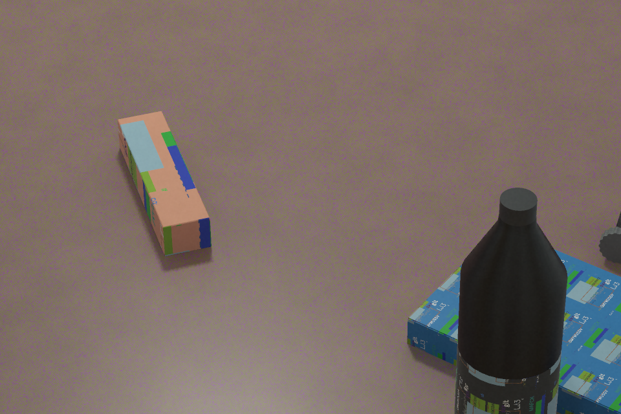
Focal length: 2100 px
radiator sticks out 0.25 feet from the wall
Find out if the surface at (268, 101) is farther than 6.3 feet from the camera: Yes.
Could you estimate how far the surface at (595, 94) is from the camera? The depth is 7.6 feet.
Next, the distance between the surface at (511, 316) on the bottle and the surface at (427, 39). Looks like 2.5 feet.
